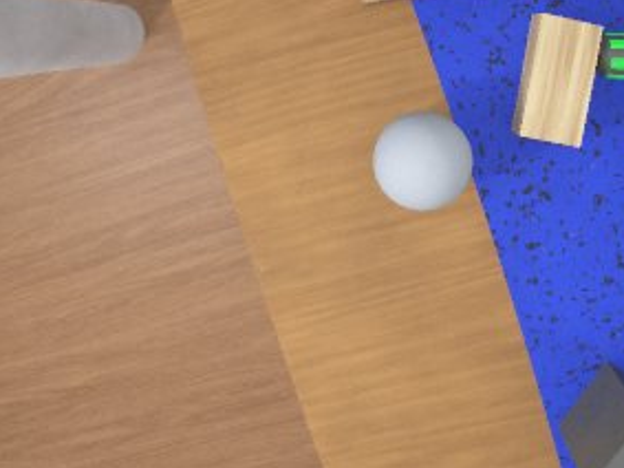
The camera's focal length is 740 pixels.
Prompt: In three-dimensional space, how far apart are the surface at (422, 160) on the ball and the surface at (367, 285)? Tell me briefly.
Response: I get 9.8 centimetres.

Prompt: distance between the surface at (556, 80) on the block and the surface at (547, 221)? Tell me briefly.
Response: Straight line: 8.2 centimetres.

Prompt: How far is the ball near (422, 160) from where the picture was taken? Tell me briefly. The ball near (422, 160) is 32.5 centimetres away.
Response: 32.5 centimetres from the camera.

